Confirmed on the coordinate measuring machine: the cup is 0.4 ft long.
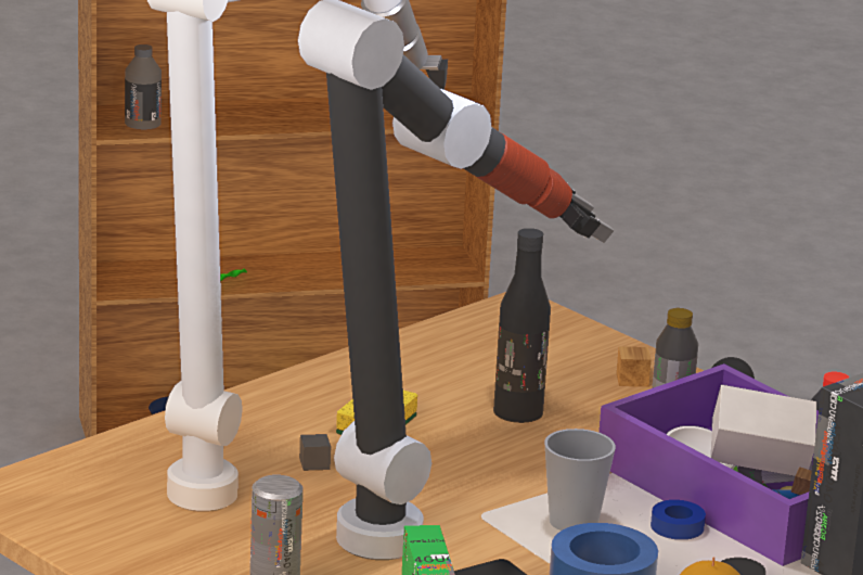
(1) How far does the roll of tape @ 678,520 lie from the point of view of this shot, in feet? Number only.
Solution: 12.9
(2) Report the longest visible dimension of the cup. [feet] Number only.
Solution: 0.4
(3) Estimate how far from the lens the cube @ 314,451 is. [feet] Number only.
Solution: 13.2
